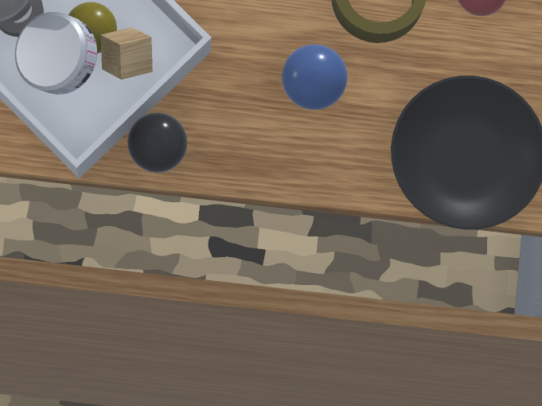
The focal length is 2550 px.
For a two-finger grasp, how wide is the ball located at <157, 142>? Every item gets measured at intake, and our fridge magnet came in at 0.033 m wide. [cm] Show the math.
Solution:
Depth ≈ 271.4 cm
Endpoints: (136, 163), (178, 121)
Span in pixels = √((178 - 136)² + (163 - 121)²) = 59 px
True span = depth × span in pixels / focal length = 271.4 × 59 / 2550 = 6.3 cm
